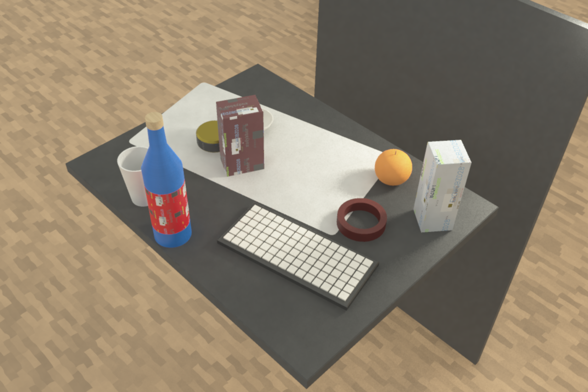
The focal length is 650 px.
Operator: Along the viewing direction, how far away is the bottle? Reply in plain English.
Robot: I'd estimate 1194mm.
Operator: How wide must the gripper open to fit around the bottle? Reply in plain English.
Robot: It's about 74mm across.
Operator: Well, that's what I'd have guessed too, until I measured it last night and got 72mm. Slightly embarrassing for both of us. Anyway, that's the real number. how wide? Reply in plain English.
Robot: Using the given value, 72mm.
